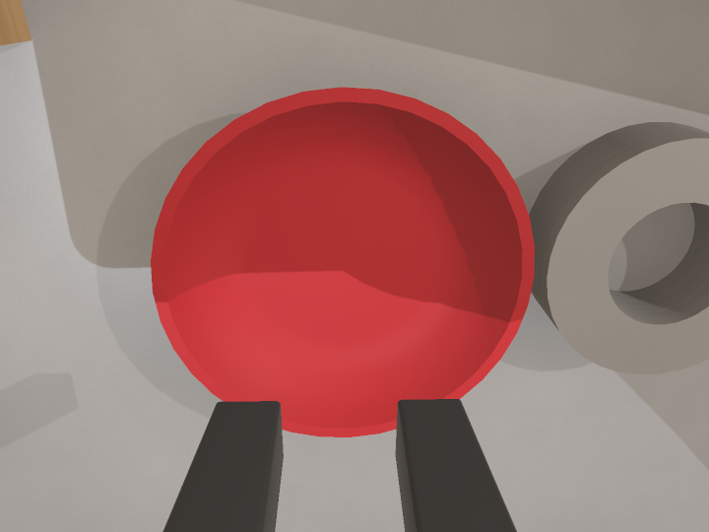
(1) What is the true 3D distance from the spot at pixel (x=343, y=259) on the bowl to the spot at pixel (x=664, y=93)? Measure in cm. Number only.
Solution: 8.9
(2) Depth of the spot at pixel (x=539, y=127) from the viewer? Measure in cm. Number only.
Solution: 15.1
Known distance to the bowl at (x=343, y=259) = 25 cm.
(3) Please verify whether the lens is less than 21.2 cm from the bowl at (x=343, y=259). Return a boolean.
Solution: False
